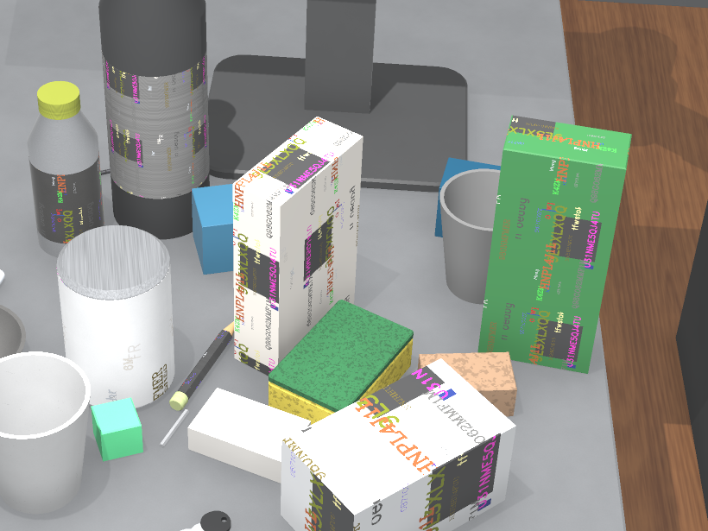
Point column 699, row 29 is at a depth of 2.87m.
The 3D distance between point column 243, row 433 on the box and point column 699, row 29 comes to 1.986m.
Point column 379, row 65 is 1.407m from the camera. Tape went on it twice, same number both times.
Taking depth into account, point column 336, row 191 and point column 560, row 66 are 0.42m apart.
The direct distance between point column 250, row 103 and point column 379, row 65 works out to 0.124m.
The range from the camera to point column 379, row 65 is 1.407m.
